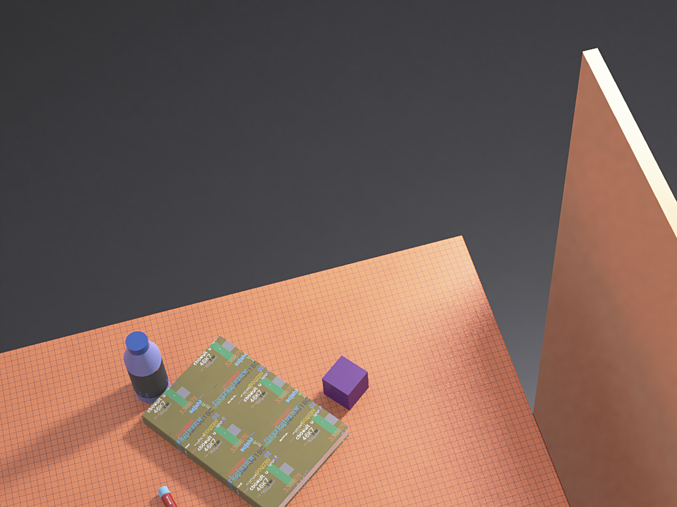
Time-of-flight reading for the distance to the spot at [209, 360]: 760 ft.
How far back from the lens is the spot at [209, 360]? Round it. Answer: That 760 ft doesn't fit this picture. I'd estimate 6 ft.
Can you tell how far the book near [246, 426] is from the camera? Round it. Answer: Estimated at 6 ft.
